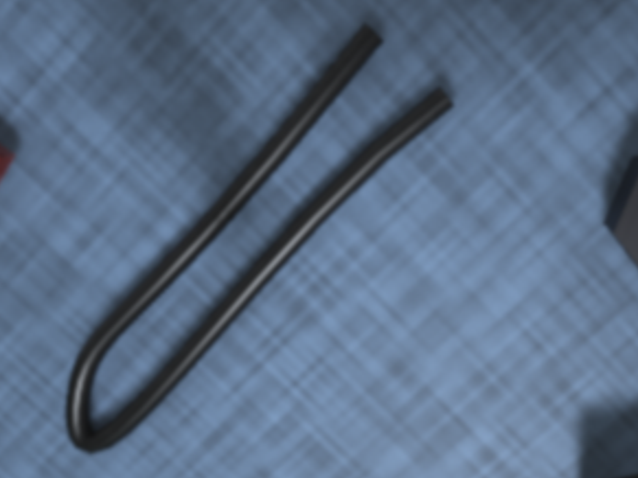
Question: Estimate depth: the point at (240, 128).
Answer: 7 inches

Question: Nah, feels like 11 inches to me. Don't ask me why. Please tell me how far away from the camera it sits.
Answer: 7 inches

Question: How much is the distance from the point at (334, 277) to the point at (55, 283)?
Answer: 3 inches

